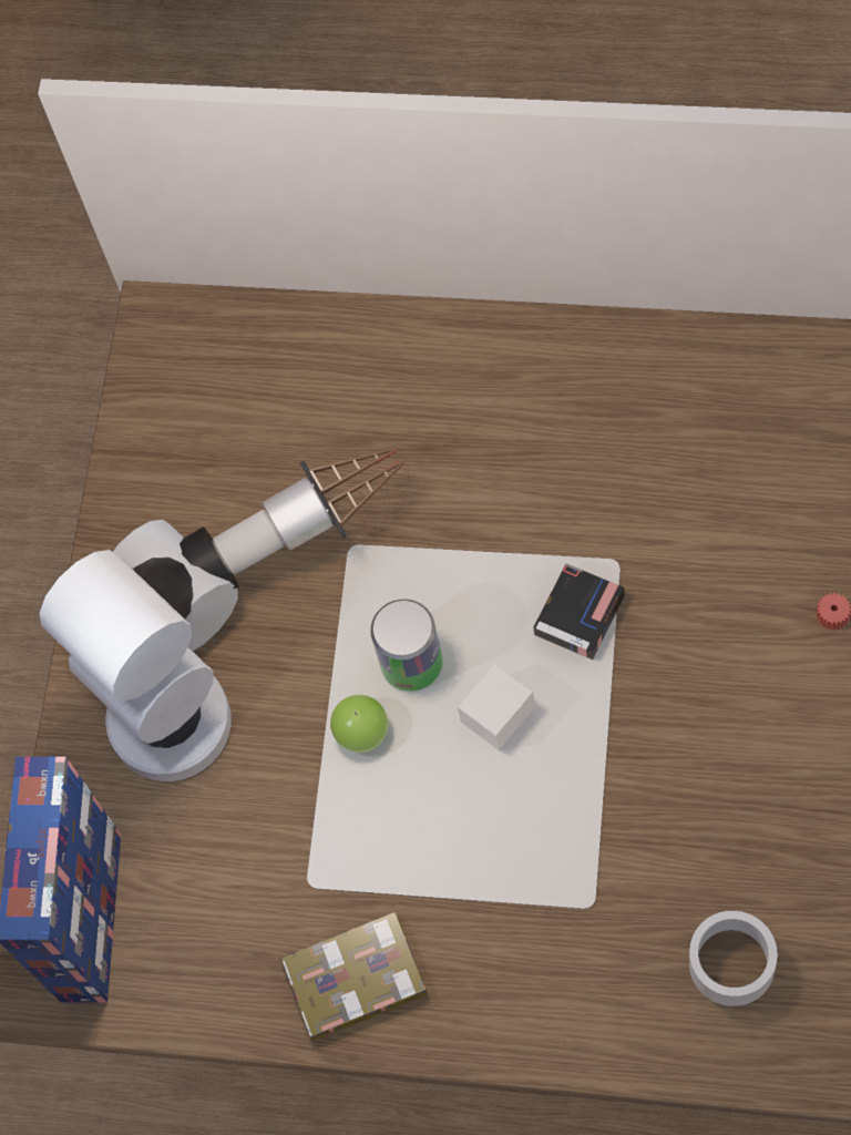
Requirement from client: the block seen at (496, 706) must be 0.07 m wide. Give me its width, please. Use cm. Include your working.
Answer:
Distance from the camera ~ 263.8 cm
Edges: (474, 688), (518, 725)
Span in the image = sqrt((518 - 474)**2 + (725 - 688)**2) = 57 px
Focal length ~ 2310 px
True span = distance from the camera * span in the image / focal length = 263.8 * 57 / 2310 = 6.5 cm
